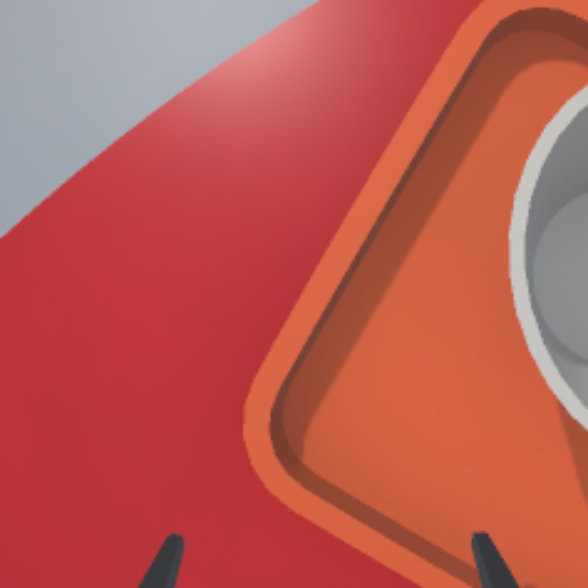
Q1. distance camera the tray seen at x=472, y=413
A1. 7.5 inches

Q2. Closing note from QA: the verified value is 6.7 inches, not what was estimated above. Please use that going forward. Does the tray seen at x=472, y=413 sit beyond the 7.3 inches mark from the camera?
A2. no

